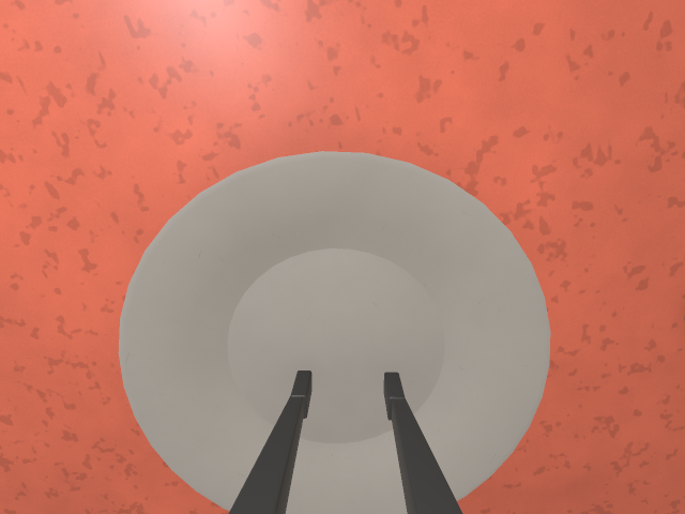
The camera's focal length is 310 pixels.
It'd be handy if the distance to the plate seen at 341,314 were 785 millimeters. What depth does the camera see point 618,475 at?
196 millimeters
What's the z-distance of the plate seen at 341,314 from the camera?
163 millimeters
